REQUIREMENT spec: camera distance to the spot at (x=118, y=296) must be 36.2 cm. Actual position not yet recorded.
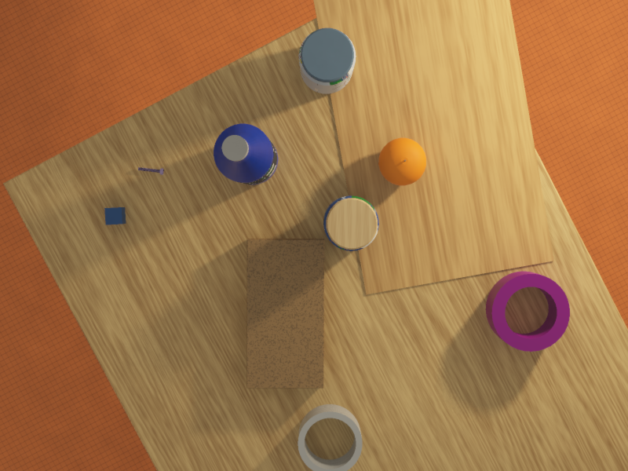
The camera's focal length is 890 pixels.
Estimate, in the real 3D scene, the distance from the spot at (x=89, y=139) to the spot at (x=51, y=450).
Between the spot at (x=89, y=139) and the spot at (x=51, y=450), the distance is 102.3 cm.
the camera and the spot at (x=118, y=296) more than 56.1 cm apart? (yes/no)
yes
